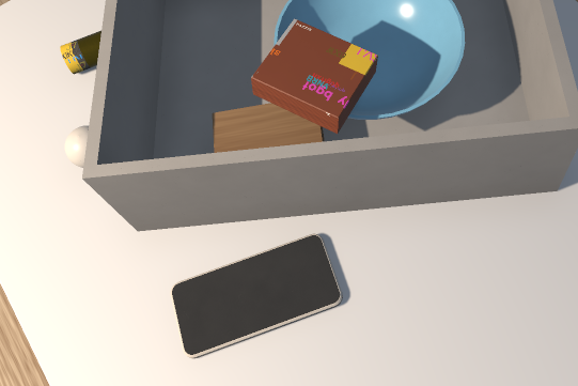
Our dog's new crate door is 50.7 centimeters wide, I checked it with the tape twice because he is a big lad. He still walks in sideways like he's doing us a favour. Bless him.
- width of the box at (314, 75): 8.9 centimeters
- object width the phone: 7 centimeters
